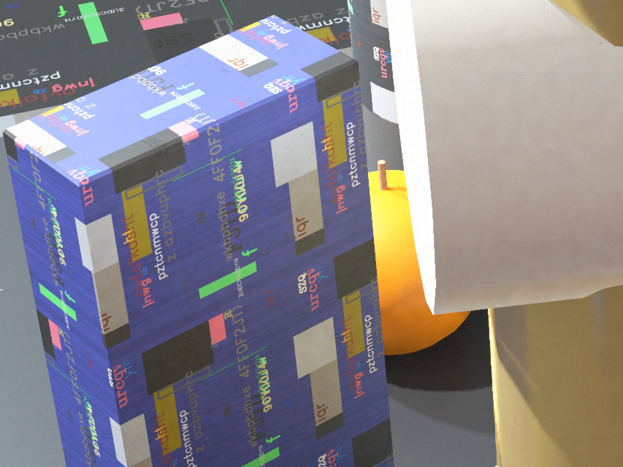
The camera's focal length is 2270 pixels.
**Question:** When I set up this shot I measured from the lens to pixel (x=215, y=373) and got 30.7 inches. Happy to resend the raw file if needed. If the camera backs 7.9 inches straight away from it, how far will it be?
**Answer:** 38.6 inches

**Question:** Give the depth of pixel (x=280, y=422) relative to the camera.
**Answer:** 31.9 inches

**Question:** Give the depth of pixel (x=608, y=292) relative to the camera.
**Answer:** 26.2 inches

